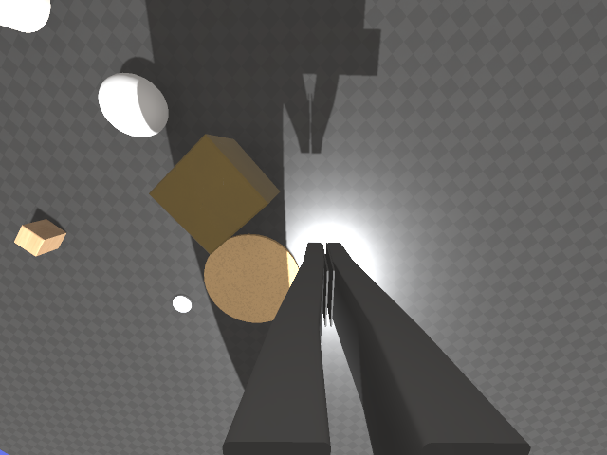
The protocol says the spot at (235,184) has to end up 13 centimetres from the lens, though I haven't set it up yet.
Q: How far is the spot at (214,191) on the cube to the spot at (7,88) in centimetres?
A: Close to 21.5 cm.
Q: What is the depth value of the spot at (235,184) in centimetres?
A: 15.7 cm from the camera.
